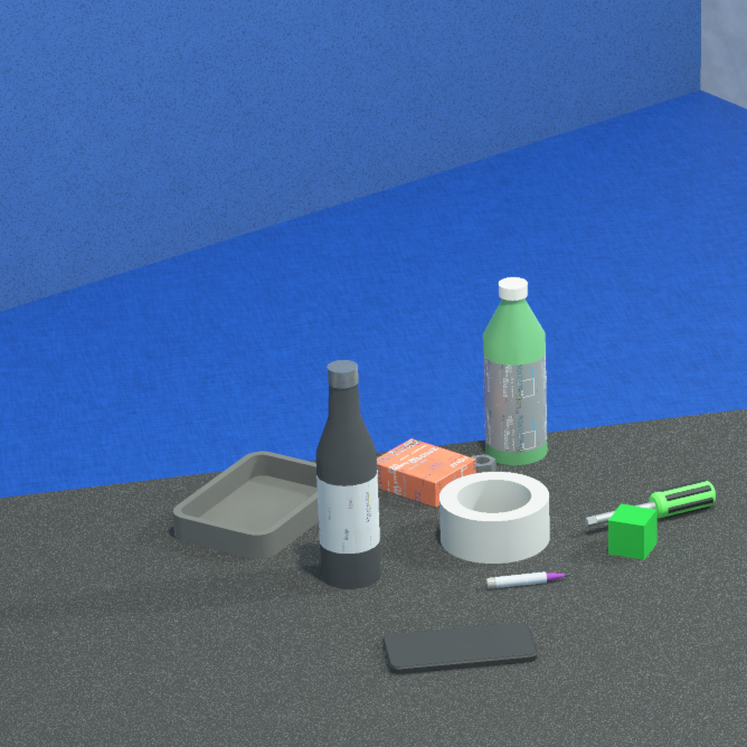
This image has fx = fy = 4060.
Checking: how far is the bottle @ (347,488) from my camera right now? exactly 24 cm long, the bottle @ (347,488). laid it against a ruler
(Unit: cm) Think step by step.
Real size = 24.0 cm (your figure)
Edge pixels: (342, 360), (351, 588)
Size in pixels = √((351 − 342)² + (588 − 360)²) = 228 px
Depth = focal length × real size / size in pixels = 4060 × 24.0 / 228 = 427.4 cm
